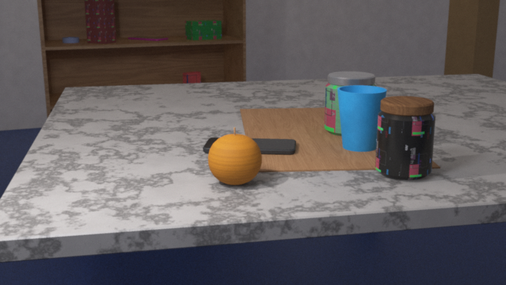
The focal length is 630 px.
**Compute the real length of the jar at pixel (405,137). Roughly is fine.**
It's 11 centimetres long.

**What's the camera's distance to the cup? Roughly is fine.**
Roughly 95 centimetres from the viewpoint.

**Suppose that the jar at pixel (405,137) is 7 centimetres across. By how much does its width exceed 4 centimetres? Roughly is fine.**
Going by the figure you gave, it's 3 centimetres.

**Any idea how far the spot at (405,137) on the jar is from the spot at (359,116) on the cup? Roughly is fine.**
It comes to 14 centimetres.

